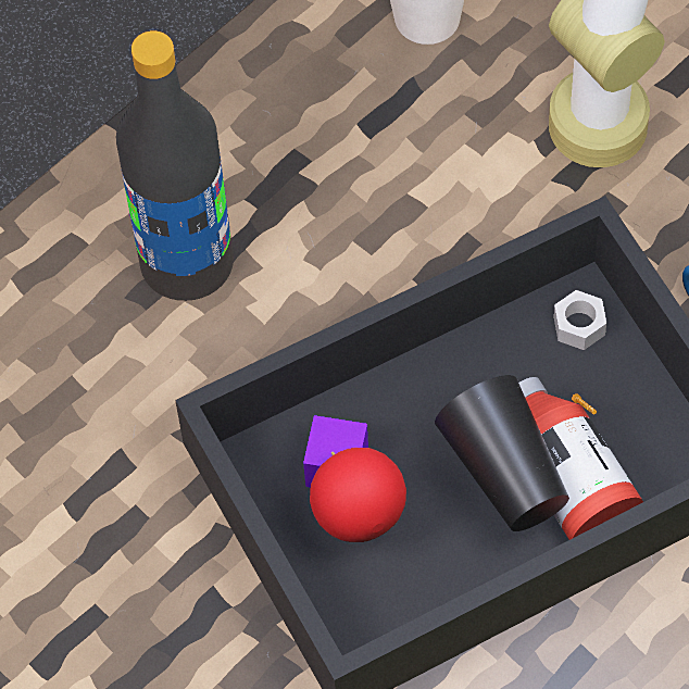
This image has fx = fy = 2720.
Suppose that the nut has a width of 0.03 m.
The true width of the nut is 0.03 m.
